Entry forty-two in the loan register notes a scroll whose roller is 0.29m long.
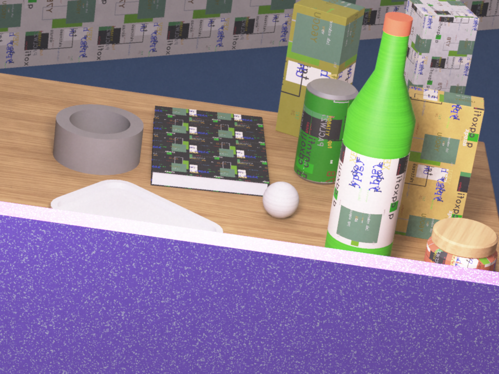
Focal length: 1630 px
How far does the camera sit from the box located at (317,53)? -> 2.13m.
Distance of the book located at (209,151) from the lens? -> 2.06m.
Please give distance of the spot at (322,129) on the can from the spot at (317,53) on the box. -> 0.15m.
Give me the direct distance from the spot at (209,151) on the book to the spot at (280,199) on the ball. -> 0.17m.
